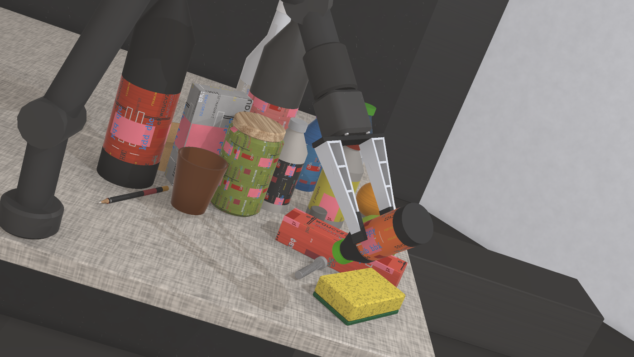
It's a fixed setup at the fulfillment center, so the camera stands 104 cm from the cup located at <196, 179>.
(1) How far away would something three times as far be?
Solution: That would be 312 cm.
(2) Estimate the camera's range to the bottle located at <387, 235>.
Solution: Depth: 79.4 cm.
